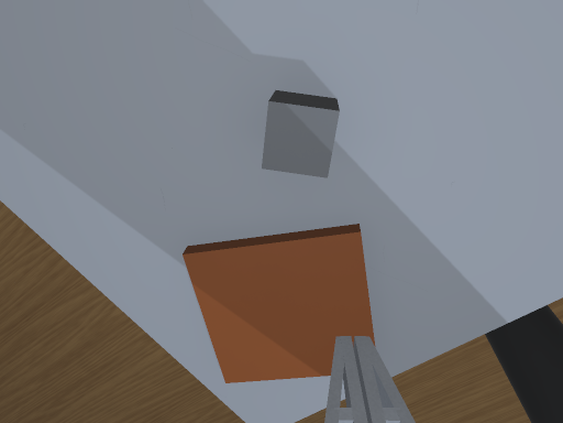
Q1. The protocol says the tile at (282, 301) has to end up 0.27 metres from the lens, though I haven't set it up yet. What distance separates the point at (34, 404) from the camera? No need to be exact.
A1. Approx. 1.5 metres.

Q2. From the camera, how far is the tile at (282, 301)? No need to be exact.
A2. Approx. 0.24 metres.

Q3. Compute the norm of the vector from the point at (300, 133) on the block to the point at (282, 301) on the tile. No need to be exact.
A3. Approx. 0.11 metres.

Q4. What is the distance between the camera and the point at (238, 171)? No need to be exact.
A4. Approx. 0.22 metres.

